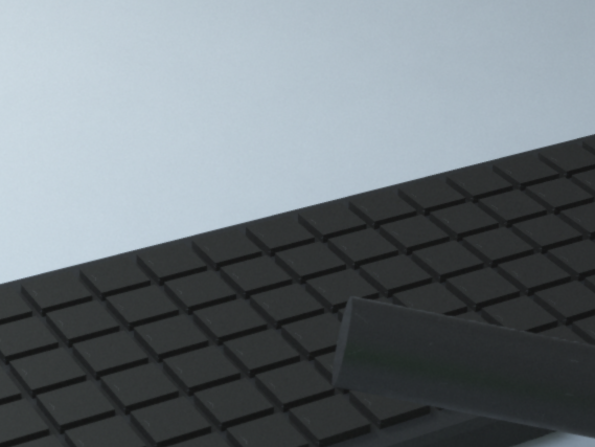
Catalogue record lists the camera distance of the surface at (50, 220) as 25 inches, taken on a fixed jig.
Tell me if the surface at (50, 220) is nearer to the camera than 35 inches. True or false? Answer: True.
